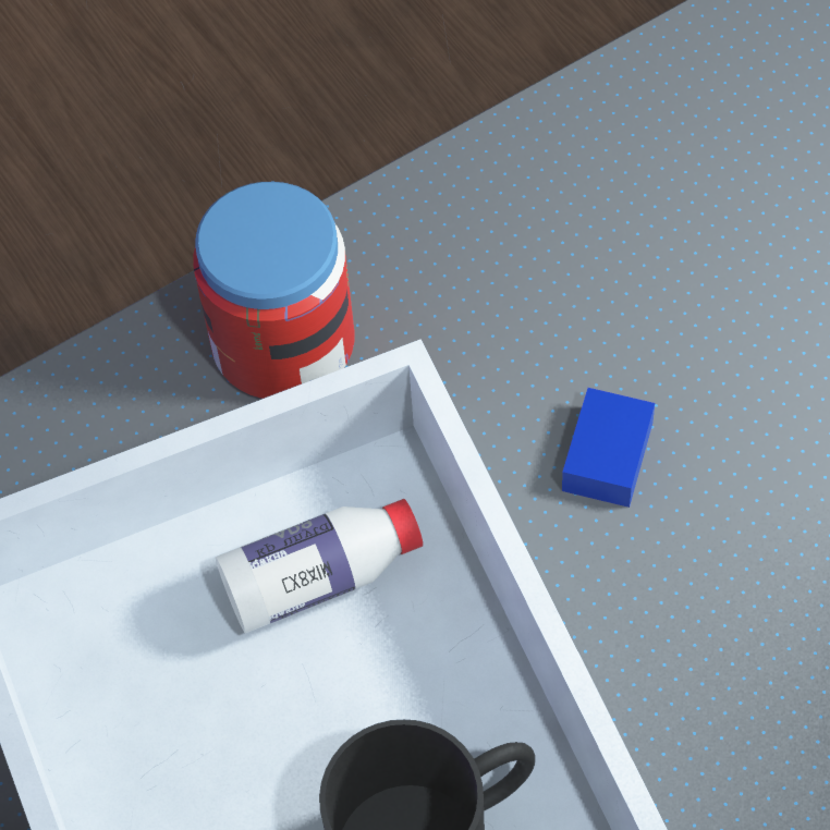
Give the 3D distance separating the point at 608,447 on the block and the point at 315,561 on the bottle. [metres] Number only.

0.19

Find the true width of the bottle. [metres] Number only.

0.05

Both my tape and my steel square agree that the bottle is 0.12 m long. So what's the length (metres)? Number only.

0.12

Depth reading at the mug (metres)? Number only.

1.29

